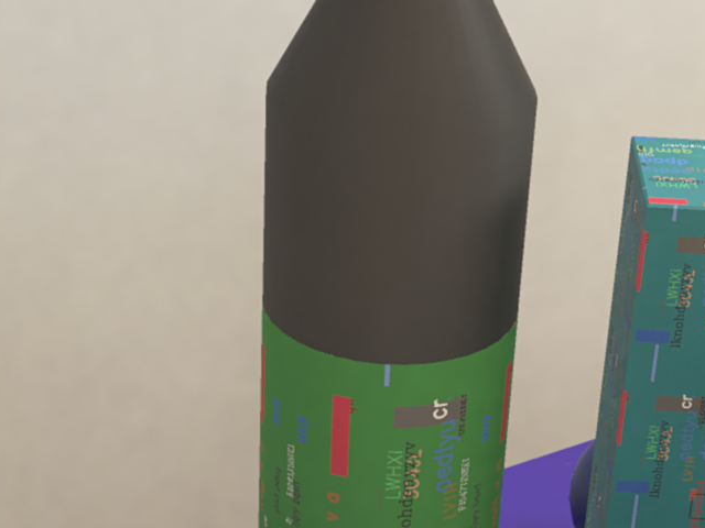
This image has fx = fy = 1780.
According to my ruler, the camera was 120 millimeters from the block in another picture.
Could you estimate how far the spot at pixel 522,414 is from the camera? It's 1158 millimeters away.
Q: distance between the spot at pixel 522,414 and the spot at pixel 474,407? My estimate is 570 millimeters.
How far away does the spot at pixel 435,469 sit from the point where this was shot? Depth: 597 millimeters.
